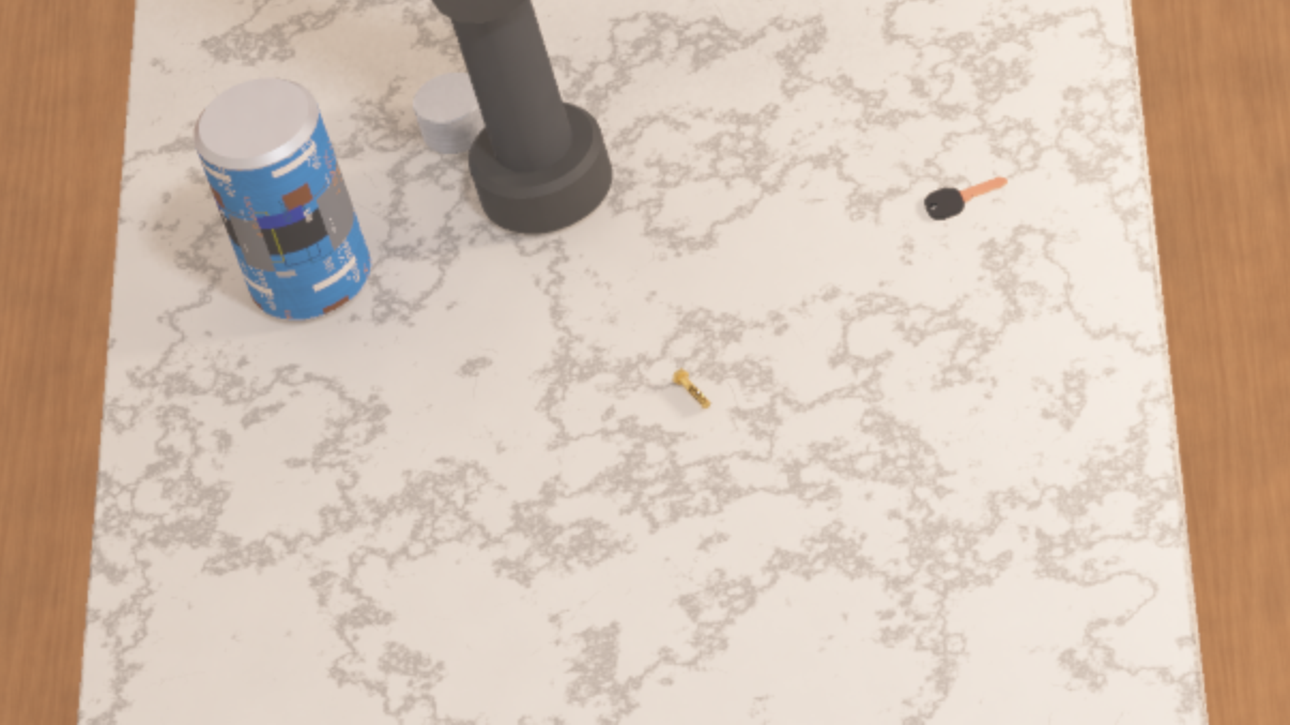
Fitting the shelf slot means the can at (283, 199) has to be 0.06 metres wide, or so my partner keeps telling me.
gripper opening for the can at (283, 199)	0.07 metres.
